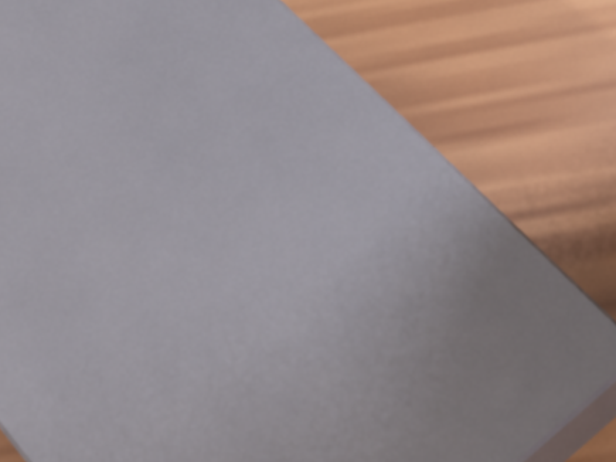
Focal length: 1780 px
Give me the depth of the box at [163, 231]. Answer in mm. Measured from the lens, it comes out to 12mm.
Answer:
About 320mm, going by the photo. Is 12mm a typo?
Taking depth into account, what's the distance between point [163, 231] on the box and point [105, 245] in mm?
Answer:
11mm
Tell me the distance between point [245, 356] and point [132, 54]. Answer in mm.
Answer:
66mm
